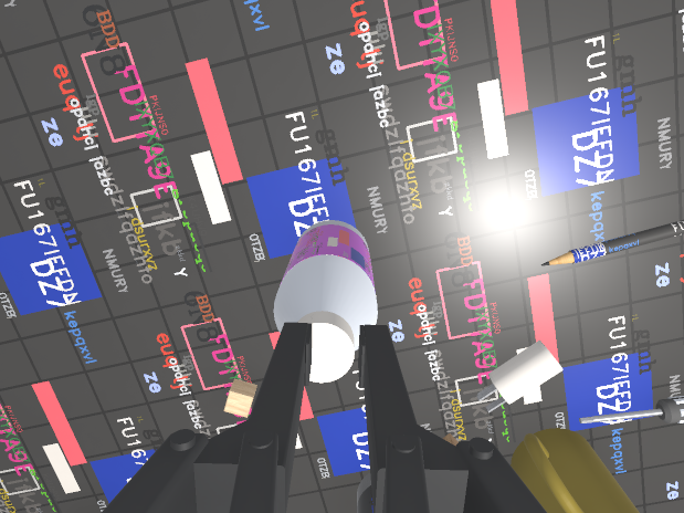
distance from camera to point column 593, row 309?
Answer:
14.4 inches
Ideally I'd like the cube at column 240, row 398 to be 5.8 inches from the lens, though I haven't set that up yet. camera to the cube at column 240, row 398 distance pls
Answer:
14.6 inches
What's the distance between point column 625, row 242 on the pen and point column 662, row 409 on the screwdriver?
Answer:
5.7 inches
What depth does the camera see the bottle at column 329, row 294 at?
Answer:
9.2 inches
